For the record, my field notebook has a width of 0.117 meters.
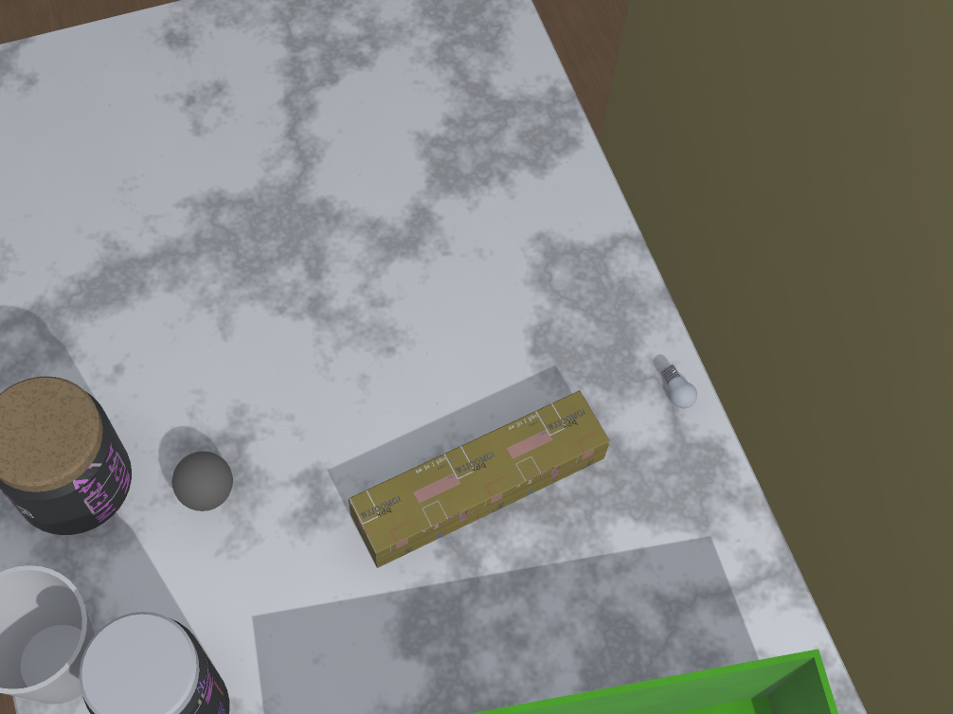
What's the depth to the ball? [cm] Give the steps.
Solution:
Physical size ≈ 4.2 cm
Edge pixels: (181, 502), (224, 459)
Size in pixels = sqrt((224 - 181)^2 + (502 - 459)^2) = 61 px
Focal length ≈ 1300 px
Distance from the camera = focal length * physical size / size in pixels = 1300 * 4.2 / 61 = 89.5 cm
